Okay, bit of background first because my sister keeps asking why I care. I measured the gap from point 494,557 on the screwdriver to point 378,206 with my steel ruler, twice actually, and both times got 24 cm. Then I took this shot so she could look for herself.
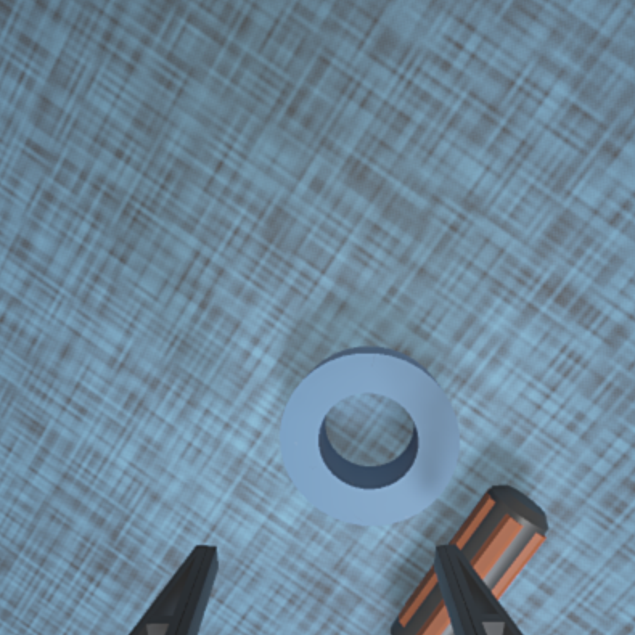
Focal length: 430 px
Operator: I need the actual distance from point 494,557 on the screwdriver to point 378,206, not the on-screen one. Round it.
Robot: 24 cm.
